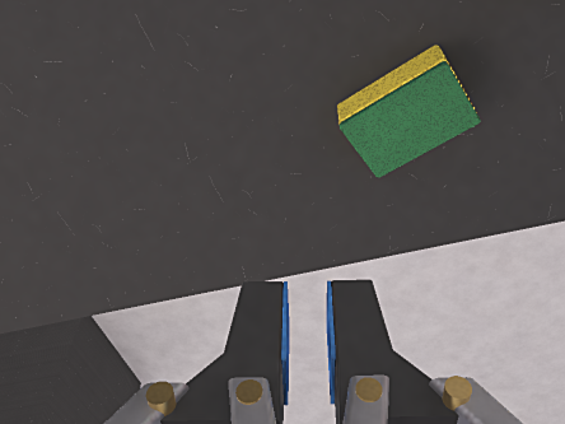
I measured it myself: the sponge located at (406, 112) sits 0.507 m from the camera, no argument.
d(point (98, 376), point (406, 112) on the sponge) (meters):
1.989
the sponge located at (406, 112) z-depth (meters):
0.507
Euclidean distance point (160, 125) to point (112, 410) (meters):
1.93
